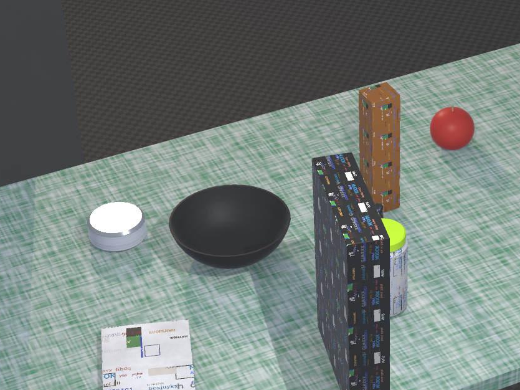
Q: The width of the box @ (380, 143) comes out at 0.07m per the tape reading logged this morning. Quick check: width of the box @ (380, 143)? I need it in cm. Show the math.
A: True size = 7.0 cm (from the question)
Answer: 7.0 cm
